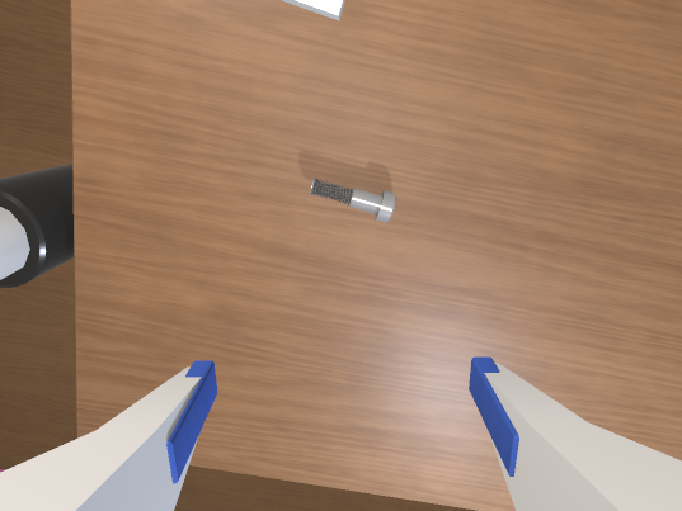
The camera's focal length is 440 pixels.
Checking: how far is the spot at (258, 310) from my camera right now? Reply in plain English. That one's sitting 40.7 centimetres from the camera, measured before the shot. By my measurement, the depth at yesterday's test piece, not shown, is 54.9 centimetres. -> Depth: 40.7 centimetres.
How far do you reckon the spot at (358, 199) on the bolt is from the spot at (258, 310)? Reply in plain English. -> It comes to 14.2 centimetres.
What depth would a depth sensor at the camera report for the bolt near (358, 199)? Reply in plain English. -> 35.1 centimetres from the camera.
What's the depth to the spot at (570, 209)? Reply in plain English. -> The camera is 36.8 centimetres from the spot at (570, 209).
